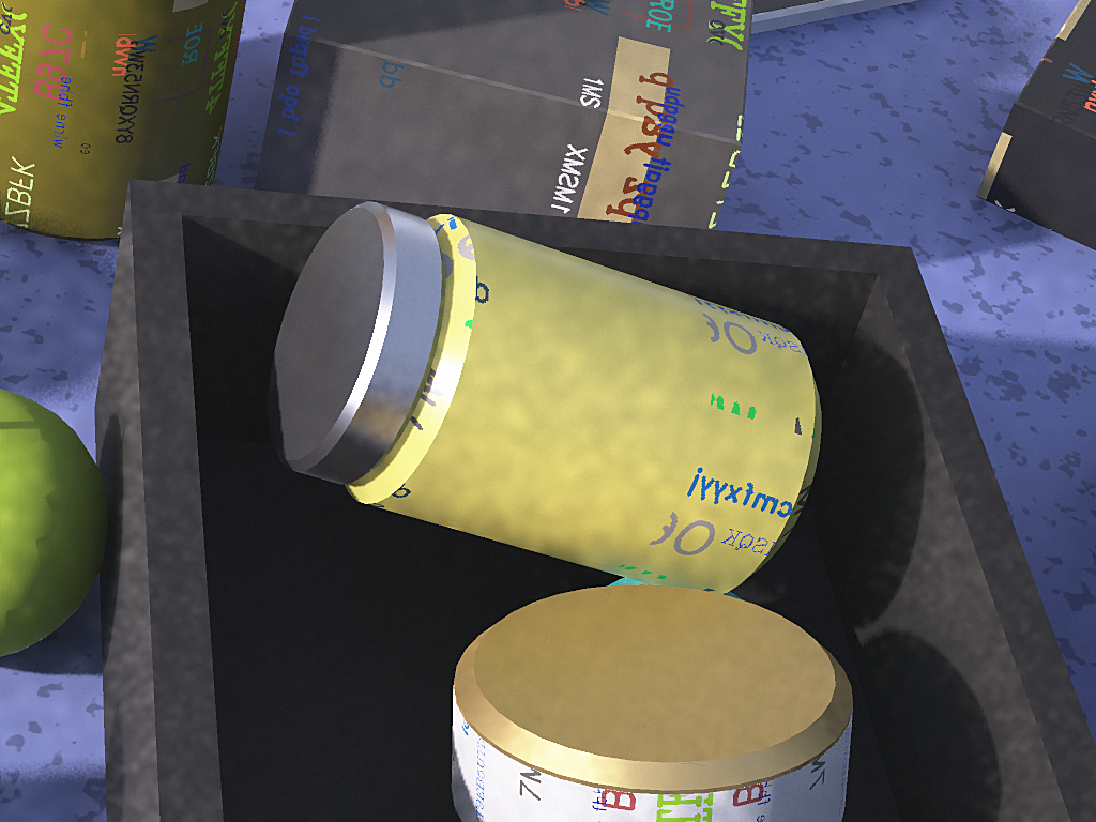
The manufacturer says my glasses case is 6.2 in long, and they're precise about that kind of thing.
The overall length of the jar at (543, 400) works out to 5 in.
